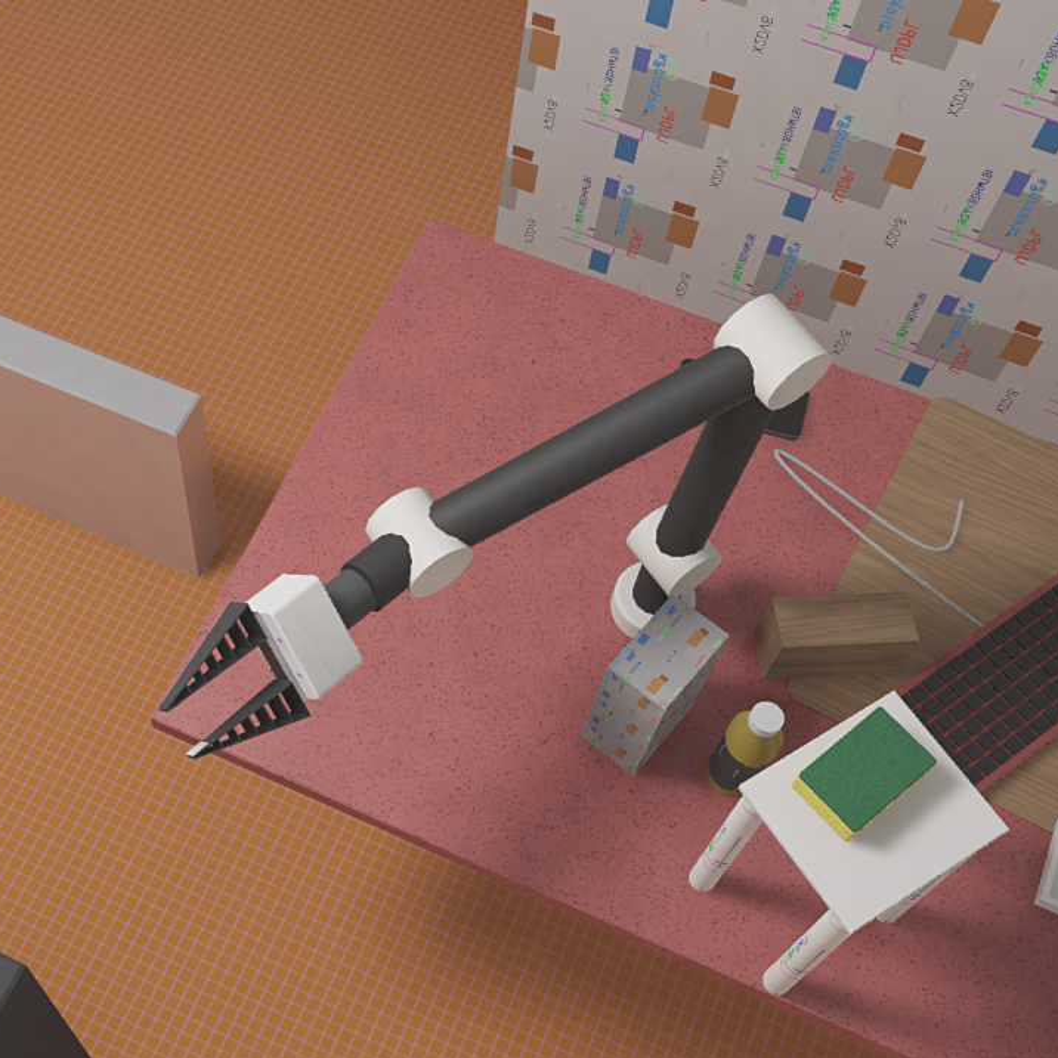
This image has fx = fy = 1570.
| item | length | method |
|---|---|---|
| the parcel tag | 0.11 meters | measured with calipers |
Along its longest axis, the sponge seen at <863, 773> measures 0.1 meters.
